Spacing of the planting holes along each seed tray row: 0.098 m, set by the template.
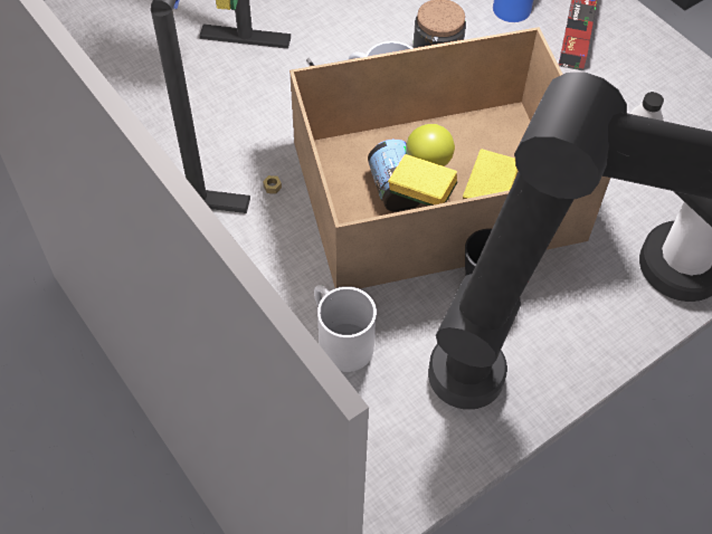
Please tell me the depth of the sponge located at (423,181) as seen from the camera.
1.47 m.
